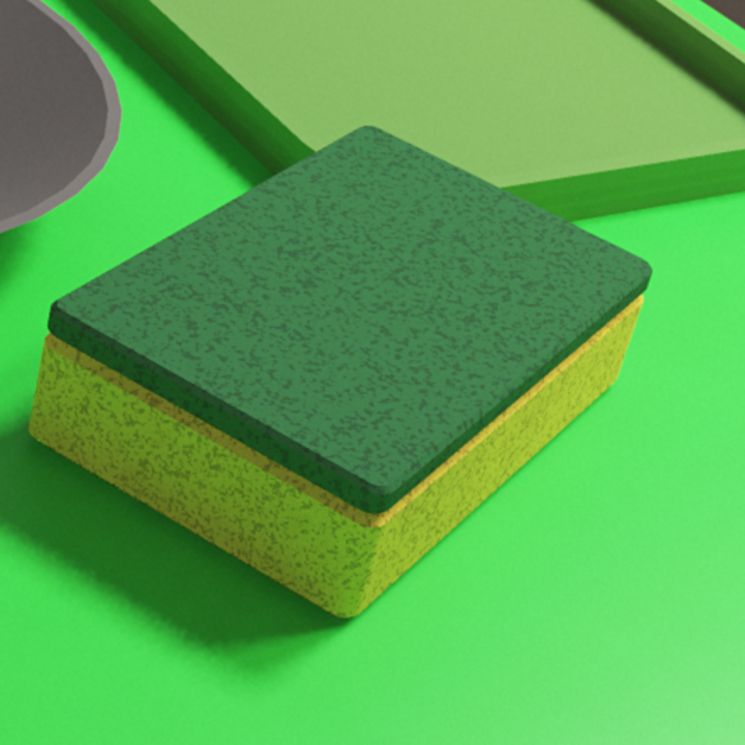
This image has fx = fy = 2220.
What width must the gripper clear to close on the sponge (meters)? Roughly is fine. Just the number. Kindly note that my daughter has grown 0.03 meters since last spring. 0.08
